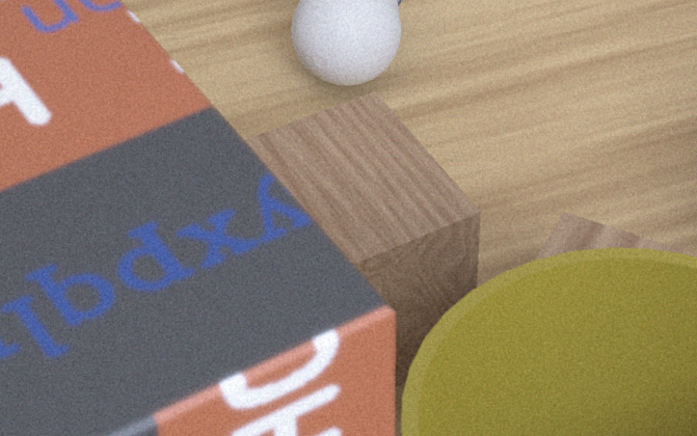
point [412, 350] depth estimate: 467 mm
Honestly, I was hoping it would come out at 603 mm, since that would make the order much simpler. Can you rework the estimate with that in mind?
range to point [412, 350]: 467 mm
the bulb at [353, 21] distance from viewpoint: 532 mm
